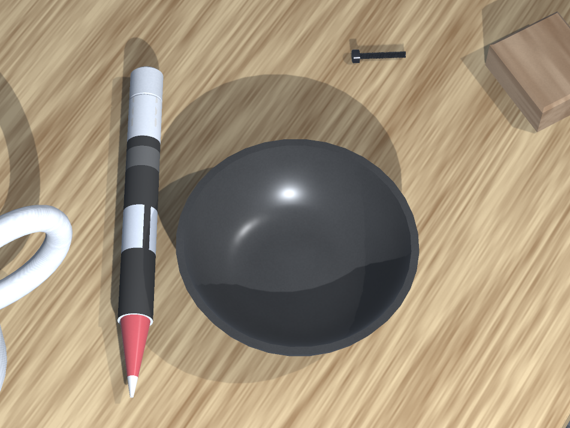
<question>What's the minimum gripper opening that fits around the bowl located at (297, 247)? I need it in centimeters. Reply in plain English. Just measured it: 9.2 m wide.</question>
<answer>About 9.2 centimeters, going by the photo. Is 9.2 m a typo?</answer>
